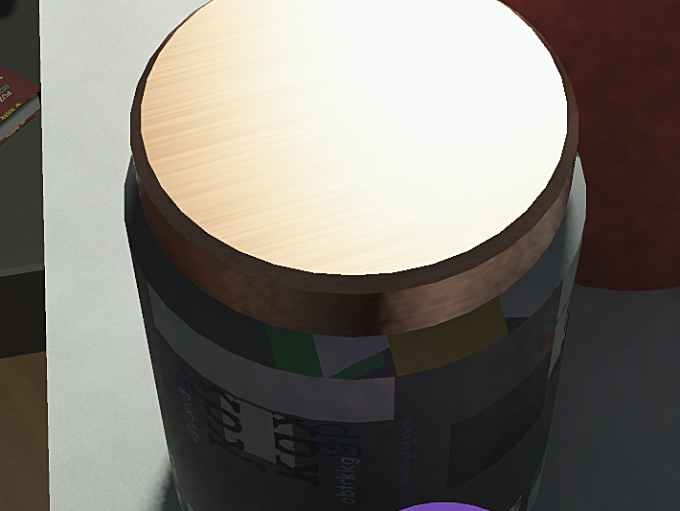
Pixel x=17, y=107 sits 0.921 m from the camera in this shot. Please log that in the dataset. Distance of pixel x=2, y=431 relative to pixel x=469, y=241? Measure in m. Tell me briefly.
I get 0.631 m.
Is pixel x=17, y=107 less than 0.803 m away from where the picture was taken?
No.
